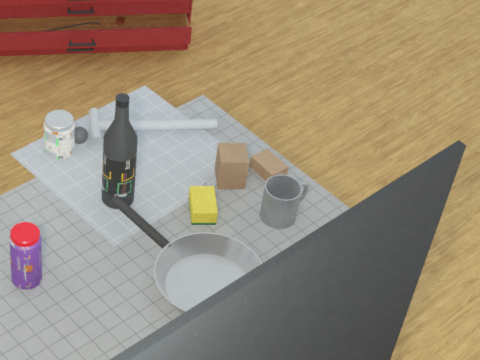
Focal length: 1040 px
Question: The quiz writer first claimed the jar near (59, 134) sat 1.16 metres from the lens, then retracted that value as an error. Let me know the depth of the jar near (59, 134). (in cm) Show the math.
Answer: Real size ~ 7.1 cm
Endpoints: (44, 134), (74, 134)
Size in the image = 74 - 44 = 30 px
Distance from the camera = focal length * real size / size in the image = 1040 * 7.1 / 30 = 246.1 cm
